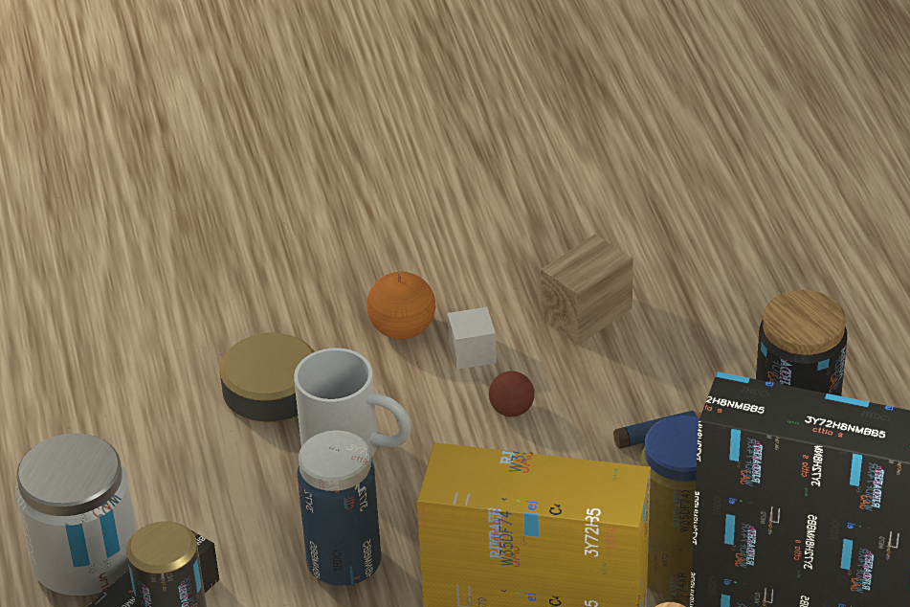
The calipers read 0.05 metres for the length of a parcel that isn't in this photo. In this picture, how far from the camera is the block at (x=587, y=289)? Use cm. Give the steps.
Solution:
Real size ≈ 9.9 cm
Endpoints: (542, 318), (632, 258)
Size in pixels = √((632 − 542)² + (318 − 258)²) = 108 px
Focal length ≈ 2550 px
Depth = focal length × real size / size in pixels = 2550 × 9.9 / 108 = 233.8 cm
